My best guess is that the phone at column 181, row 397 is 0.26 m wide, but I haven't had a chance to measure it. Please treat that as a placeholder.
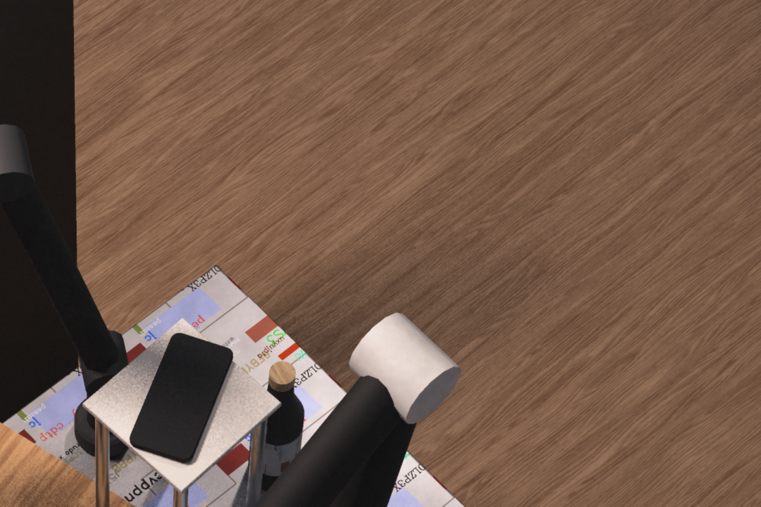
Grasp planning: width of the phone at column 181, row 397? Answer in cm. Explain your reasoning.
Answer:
Distance: about 340.0 cm
Endpoints: (151, 385), (212, 409)
Apparent span = sqrt((212 - 151)^2 + (409 - 385)^2) = 66 px
Focal length: about 3110 px
Real span = distance * apparent span / focal length = 340.0 * 66 / 3110 = 7.2 cm
